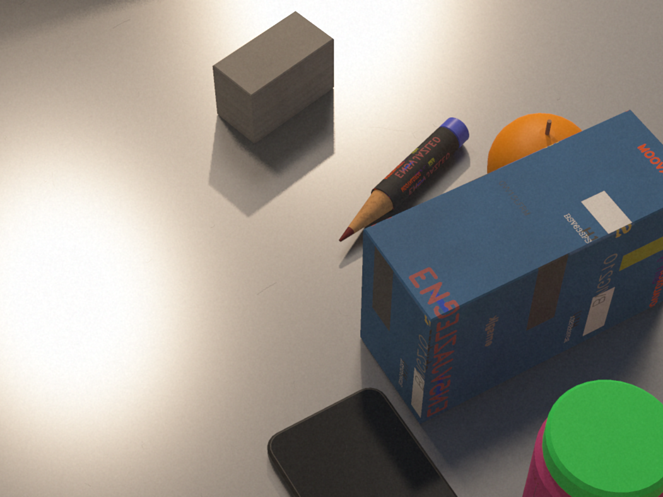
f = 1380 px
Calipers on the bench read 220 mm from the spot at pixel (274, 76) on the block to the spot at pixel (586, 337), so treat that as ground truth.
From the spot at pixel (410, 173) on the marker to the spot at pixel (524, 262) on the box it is 144 mm.
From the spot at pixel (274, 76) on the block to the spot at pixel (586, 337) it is 220 mm.
